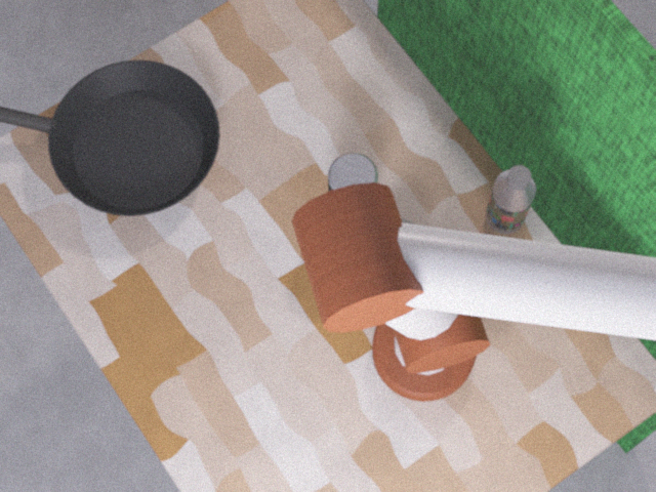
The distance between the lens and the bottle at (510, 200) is 162 cm.
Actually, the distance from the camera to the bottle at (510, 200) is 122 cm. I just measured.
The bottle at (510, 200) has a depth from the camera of 122 cm.
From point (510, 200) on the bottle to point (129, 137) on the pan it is 41 cm.
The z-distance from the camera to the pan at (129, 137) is 133 cm.
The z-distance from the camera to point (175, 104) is 134 cm.
